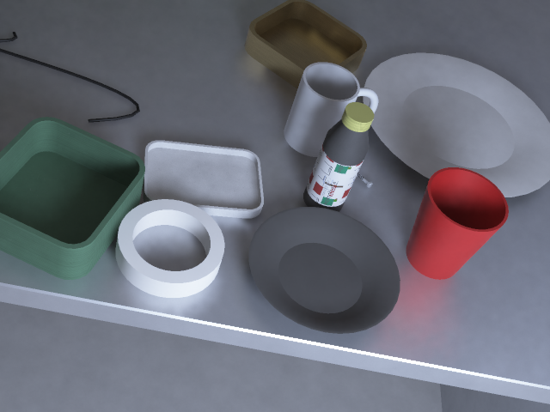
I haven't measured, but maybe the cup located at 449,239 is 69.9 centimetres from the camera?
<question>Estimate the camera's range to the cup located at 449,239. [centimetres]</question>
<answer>Around 82.2 cm.</answer>
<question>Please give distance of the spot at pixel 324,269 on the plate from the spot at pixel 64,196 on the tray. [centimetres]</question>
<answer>27.3 cm</answer>
